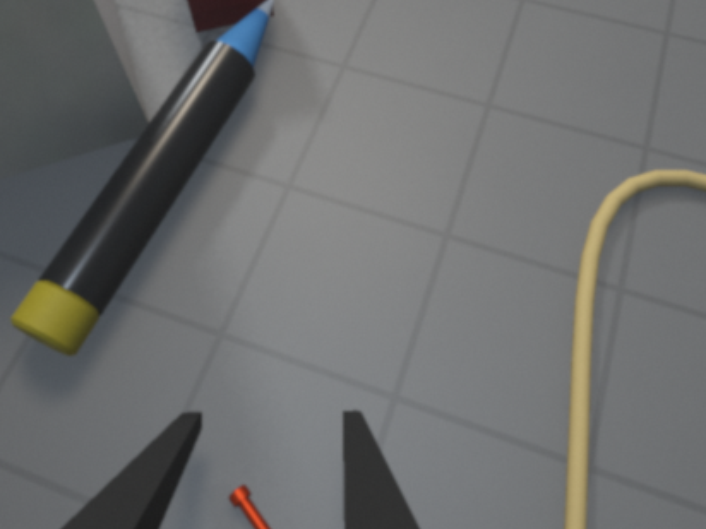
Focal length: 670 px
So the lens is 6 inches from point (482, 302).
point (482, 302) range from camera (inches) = 6
